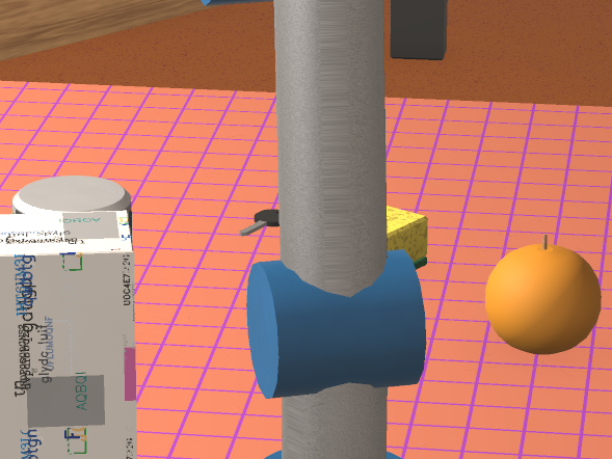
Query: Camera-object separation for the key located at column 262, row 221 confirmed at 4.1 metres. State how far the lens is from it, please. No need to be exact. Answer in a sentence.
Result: Measured from the camera, the key located at column 262, row 221 is 4.1 metres away.
